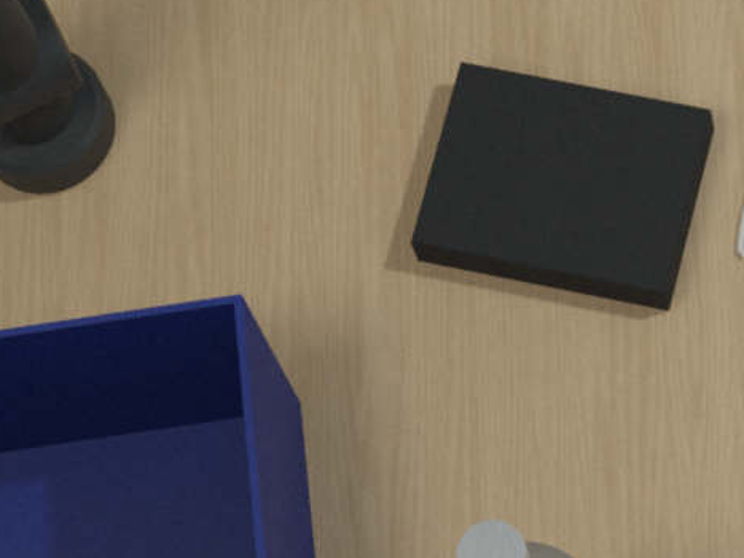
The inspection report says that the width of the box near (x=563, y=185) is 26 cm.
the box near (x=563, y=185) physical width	26 cm.
